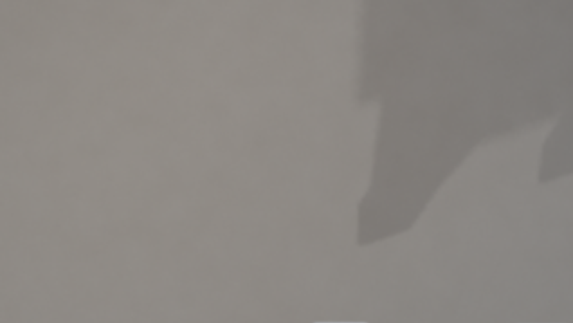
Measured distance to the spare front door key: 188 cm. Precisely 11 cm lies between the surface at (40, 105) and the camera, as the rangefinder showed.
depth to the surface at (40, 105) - 11 cm
